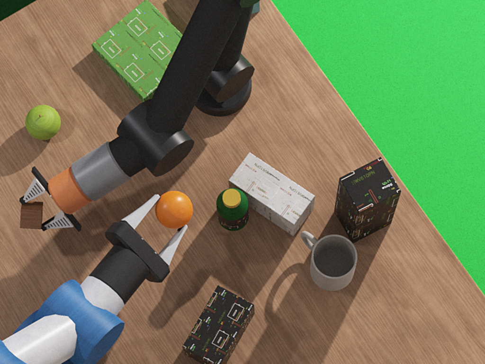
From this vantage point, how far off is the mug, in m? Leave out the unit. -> 2.28
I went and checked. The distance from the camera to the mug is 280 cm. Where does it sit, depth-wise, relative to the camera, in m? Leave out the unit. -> 2.8
